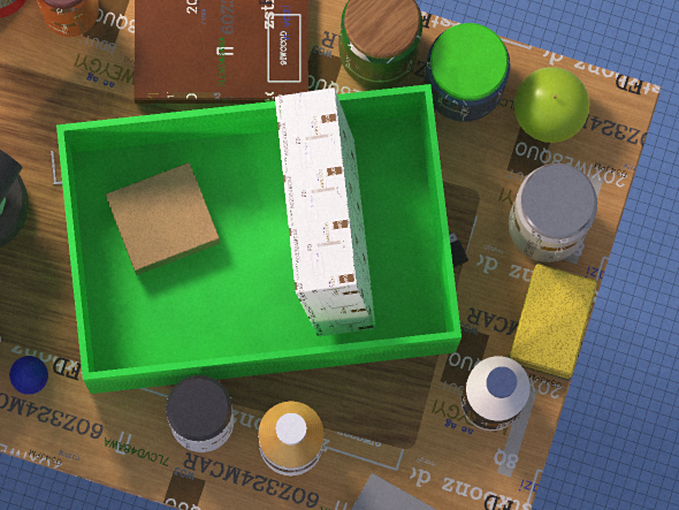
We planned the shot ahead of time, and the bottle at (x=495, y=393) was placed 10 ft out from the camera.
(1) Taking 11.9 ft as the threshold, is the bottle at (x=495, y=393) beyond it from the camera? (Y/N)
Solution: N.
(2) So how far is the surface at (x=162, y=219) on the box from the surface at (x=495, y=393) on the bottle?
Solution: 1.3 ft.
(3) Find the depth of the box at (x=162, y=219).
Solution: 10.5 ft.
